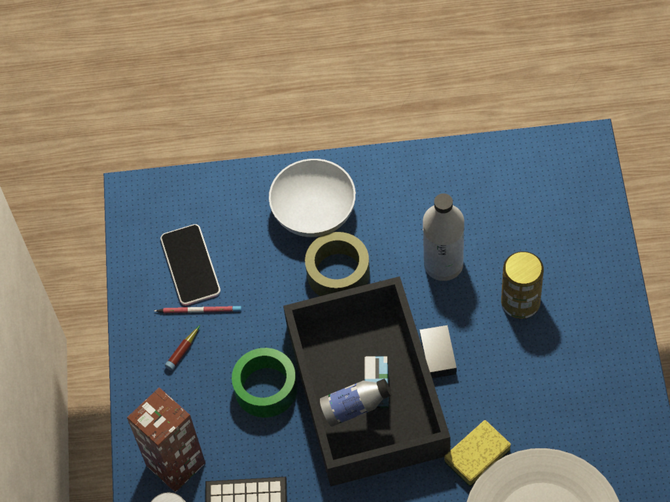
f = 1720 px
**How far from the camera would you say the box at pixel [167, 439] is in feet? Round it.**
9

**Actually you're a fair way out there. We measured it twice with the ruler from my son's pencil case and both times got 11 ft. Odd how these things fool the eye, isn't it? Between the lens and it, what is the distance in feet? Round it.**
11

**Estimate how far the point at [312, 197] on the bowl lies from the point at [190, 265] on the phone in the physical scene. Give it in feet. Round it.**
1

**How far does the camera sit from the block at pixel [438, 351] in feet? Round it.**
12

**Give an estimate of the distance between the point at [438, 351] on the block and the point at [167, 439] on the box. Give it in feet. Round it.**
2

